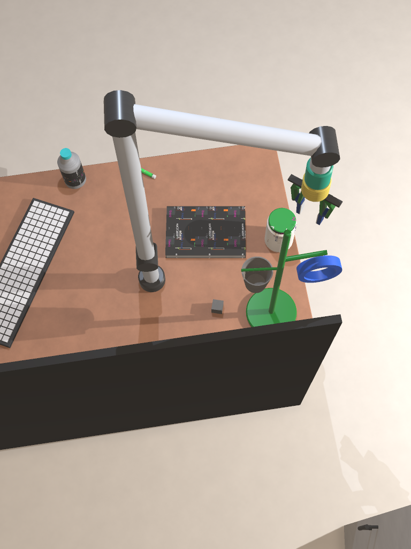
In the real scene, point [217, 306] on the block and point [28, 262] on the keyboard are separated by 55 cm, point to point.
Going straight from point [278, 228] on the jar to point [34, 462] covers 120 cm.
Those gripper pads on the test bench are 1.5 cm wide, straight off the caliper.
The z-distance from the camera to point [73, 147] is 288 cm.
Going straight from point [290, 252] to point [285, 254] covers 45 cm.
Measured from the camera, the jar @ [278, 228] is 190 cm away.
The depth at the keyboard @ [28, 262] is 200 cm.
